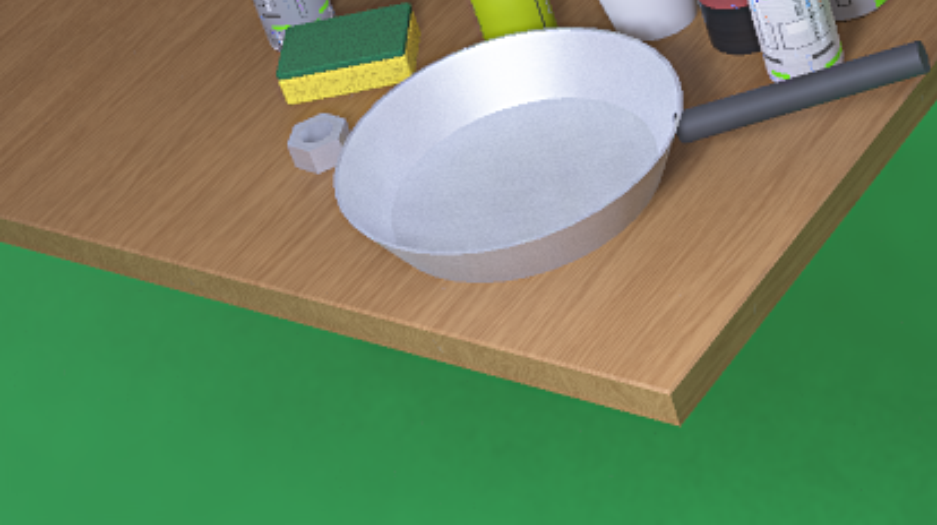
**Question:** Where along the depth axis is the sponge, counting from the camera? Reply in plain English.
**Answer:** Around 2.02 metres.

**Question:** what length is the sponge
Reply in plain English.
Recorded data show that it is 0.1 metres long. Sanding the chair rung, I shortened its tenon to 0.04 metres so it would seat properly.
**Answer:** It's 0.1 metres.

